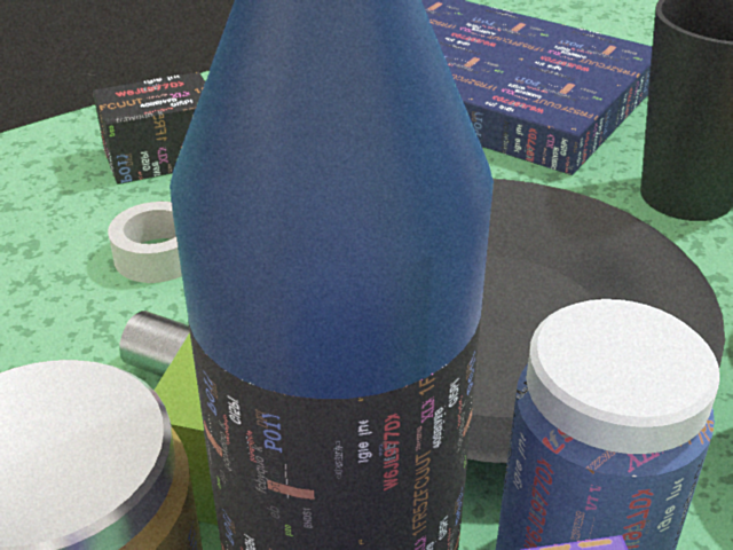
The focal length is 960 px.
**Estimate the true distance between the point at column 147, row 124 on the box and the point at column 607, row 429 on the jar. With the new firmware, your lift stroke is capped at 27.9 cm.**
36.9 cm

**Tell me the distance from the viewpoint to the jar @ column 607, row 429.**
27 cm

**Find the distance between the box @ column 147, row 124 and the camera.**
55.6 cm

